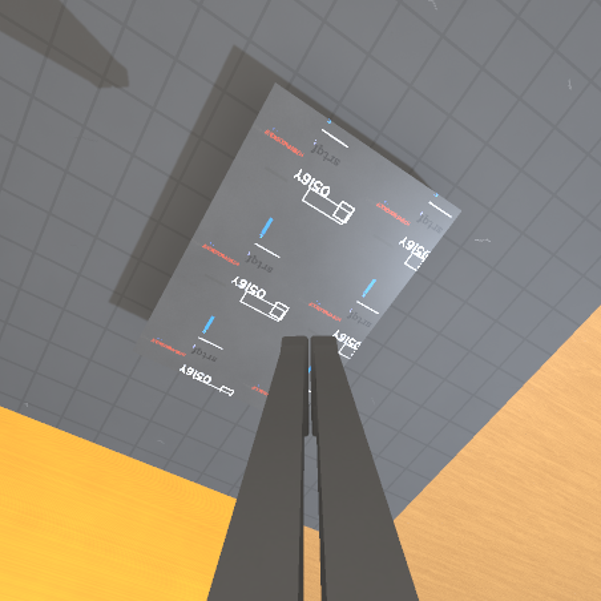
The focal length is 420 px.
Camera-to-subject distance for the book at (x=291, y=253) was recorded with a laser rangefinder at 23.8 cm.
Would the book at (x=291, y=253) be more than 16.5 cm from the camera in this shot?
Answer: Yes
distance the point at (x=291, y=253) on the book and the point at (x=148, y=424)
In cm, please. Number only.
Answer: 19.2
